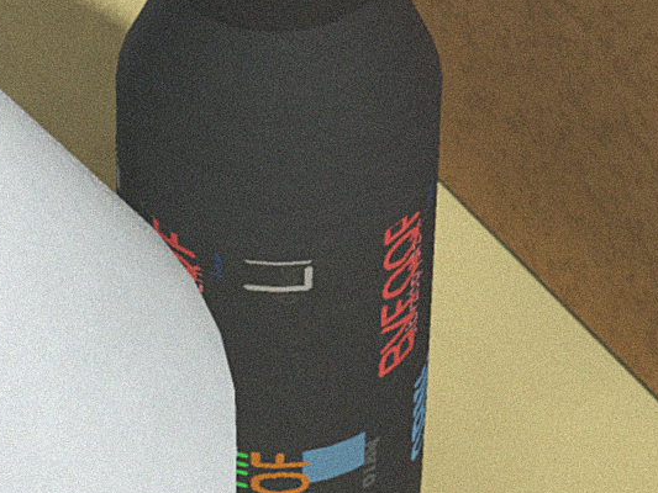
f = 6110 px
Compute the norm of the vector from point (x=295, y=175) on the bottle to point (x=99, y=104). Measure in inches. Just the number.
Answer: 5.3
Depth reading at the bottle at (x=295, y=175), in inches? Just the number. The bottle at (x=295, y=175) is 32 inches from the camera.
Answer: 32
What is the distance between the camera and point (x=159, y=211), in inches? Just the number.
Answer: 32.6
